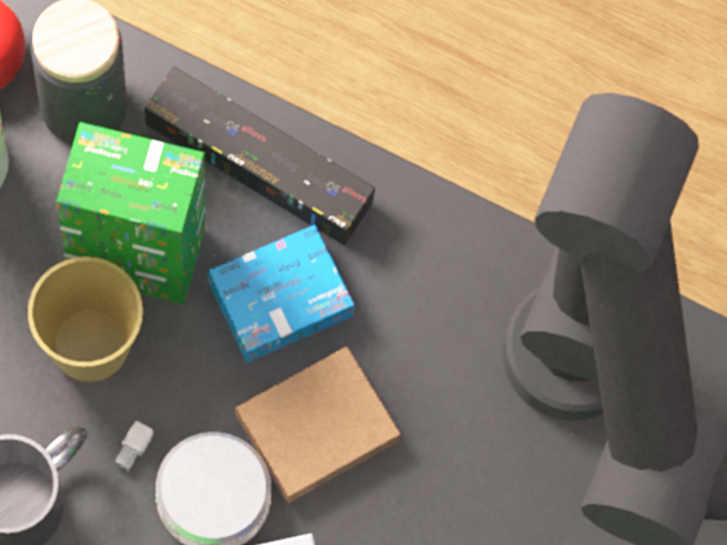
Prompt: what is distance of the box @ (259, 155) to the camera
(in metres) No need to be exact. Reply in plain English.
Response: Depth: 2.1 m.

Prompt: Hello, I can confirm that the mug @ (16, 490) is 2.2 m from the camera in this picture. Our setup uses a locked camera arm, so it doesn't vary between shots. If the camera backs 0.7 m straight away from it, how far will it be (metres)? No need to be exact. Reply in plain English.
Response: It works out to 2.9 m.

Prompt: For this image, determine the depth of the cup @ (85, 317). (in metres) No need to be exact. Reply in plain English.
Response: 2.2 m.

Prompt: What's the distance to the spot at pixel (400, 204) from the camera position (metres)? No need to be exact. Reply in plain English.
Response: The depth is 2.3 m.

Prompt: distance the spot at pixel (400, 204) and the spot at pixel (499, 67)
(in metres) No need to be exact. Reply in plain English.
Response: It comes to 1 m.

